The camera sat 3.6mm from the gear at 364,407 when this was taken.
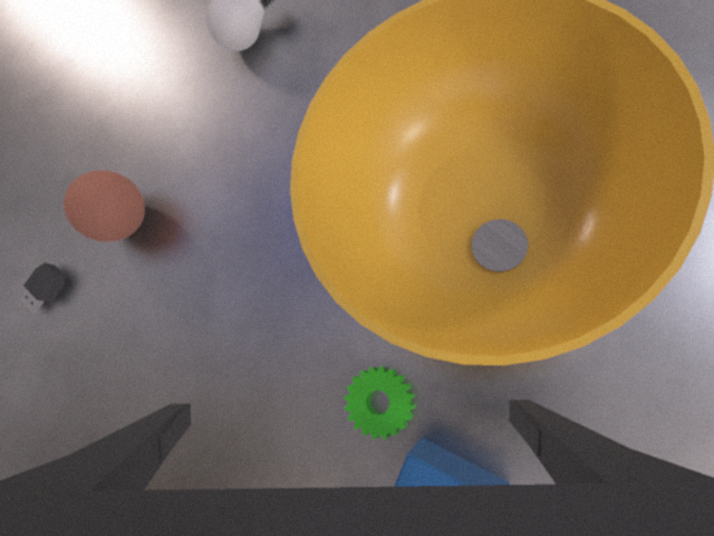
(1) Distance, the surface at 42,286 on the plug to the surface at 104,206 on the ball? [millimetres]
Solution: Around 75mm.
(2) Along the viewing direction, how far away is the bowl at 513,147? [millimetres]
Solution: Around 218mm.
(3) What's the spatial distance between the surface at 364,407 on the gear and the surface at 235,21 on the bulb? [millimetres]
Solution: Around 215mm.
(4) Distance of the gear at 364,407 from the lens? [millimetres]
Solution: Roughly 210mm. The 3.6mm figure must have the wrong number or unit.
